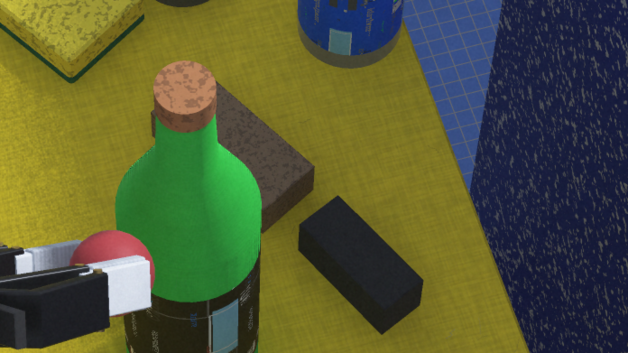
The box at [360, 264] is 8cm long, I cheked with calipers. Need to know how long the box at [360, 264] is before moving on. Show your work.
True size = 8.0 cm (from the question)
No estimate is needed, so the answer is 8.0 cm.
